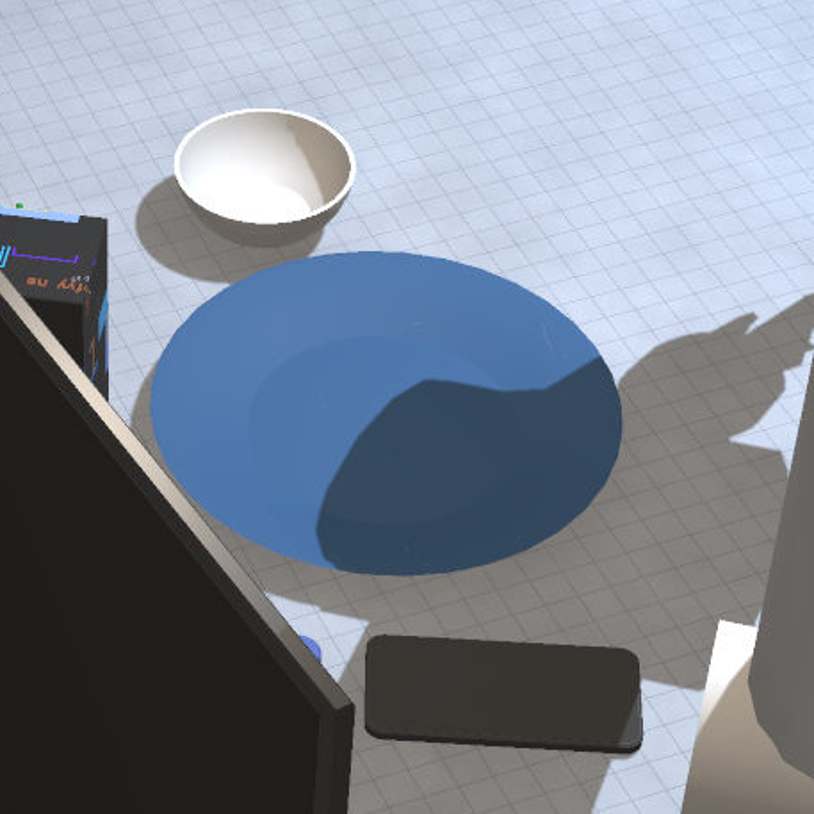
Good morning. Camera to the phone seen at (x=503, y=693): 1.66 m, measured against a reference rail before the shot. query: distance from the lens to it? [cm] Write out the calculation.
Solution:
Distance from the camera = 166.0 cm, as given
So the depth is 166.0 cm.
